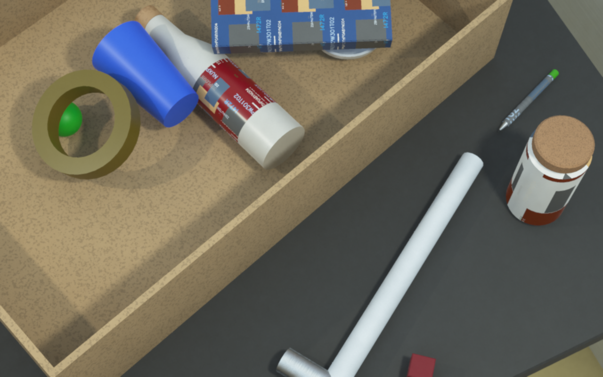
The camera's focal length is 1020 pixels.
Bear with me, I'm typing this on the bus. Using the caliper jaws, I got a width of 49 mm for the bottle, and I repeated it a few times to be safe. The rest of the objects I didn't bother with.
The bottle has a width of 49 mm.
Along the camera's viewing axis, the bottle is 928 mm out.
